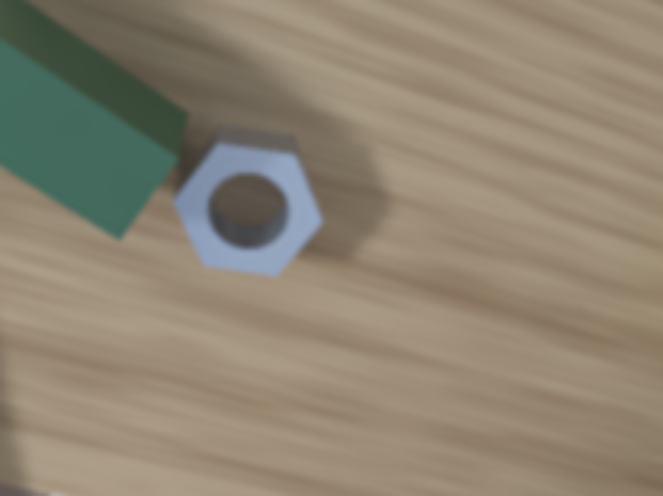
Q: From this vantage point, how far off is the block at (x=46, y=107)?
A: Around 25 centimeters
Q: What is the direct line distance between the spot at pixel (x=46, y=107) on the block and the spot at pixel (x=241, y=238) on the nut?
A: Around 6 centimeters
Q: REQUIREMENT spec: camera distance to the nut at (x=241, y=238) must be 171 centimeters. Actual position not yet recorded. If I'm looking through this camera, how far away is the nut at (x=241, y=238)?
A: Around 29 centimeters
